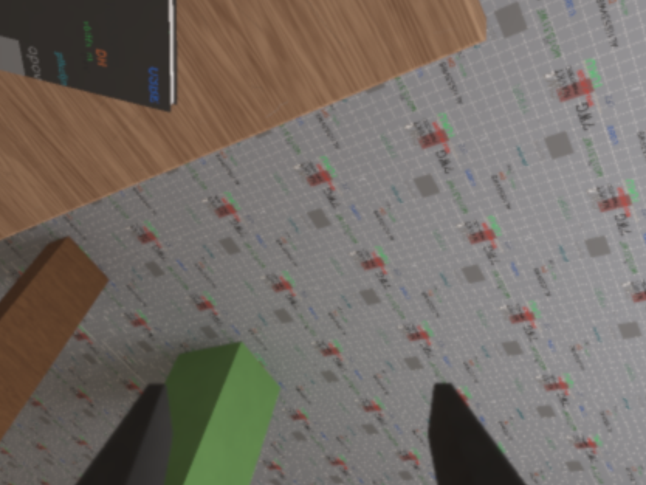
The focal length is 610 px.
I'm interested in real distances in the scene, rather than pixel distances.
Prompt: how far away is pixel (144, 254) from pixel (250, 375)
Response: 21.3 inches

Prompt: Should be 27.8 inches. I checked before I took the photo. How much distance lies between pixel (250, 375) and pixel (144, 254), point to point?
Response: 27.8 inches

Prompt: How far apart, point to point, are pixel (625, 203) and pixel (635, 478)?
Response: 58.7 inches

